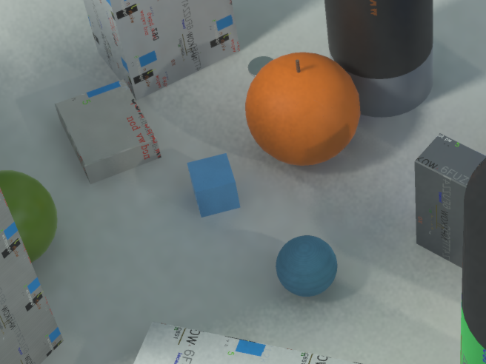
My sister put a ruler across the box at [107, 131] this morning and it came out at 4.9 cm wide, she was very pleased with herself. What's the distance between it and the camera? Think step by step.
Real span = 4.9 cm (given)
Endpoints: (71, 144), (144, 116)
Span in the image = sqrt((144 - 71)^2 + (144 - 116)^2) = 78 px
Focal length ≈ 1290 px
Depth = focal length * real span / span in the image = 1290 * 4.9 / 78 = 81.0 cm
